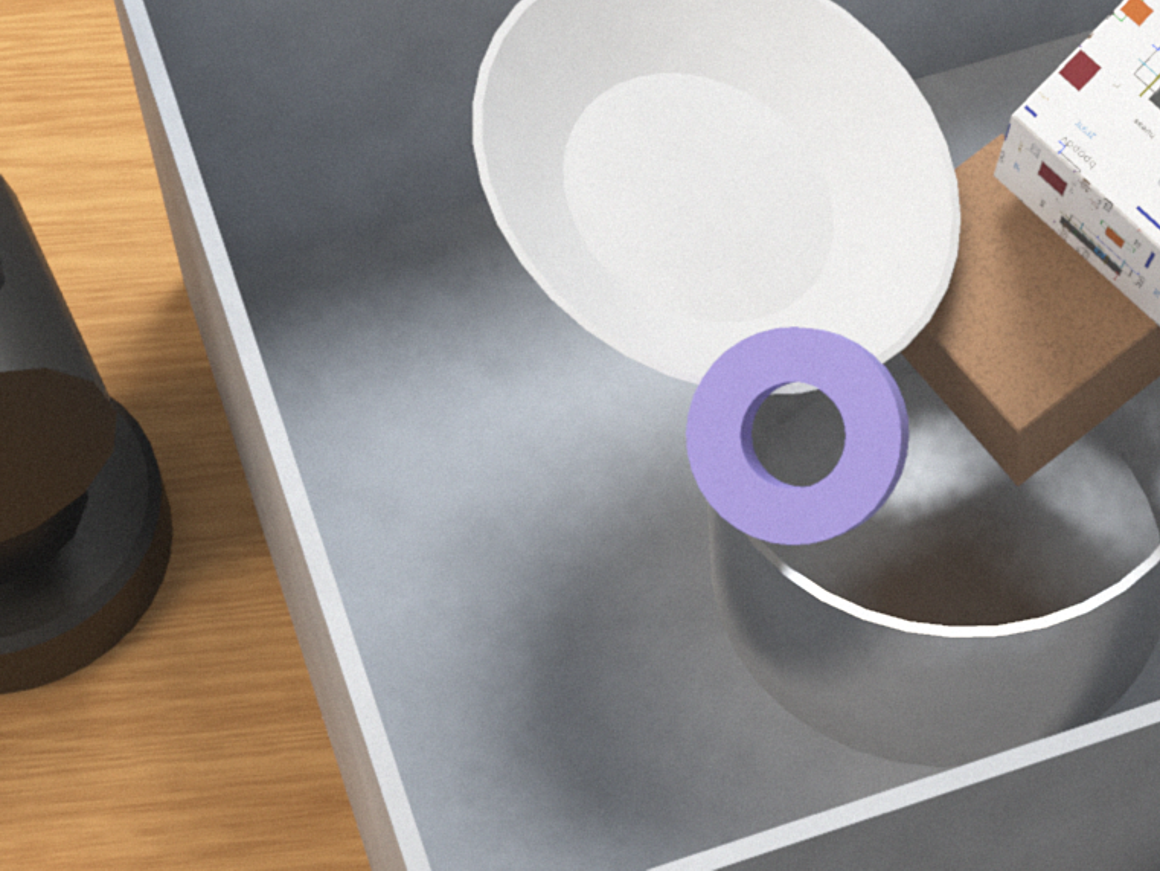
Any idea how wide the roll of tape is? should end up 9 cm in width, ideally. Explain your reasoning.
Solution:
Distance ≈ 90.4 cm
Edges: (686, 435), (909, 435)
Apparent span = 909 − 686 = 223 px
Focal length ≈ 3030 px
True span = distance × apparent span / focal length = 90.4 × 223 / 3030 = 6.7 cm
